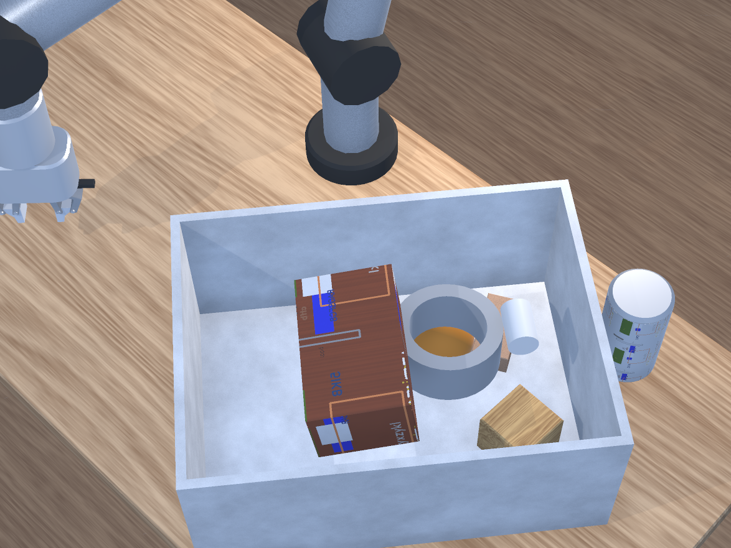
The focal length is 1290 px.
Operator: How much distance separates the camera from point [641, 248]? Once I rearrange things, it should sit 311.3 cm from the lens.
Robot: Approximately 224.4 cm
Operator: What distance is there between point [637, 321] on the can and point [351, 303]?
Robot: Approximately 28.7 cm
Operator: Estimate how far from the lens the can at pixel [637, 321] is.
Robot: Approximately 125.9 cm
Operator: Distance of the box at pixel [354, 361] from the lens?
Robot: Approximately 115.3 cm
